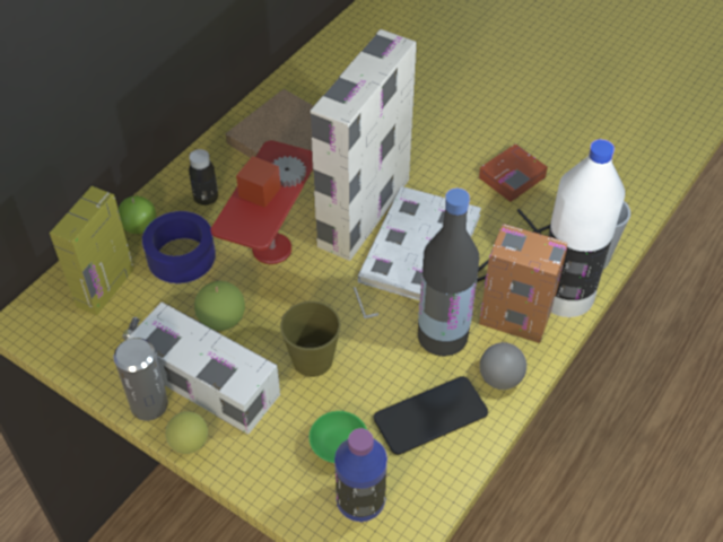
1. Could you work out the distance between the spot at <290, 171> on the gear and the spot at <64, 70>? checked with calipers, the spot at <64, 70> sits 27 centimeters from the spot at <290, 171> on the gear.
27 centimeters
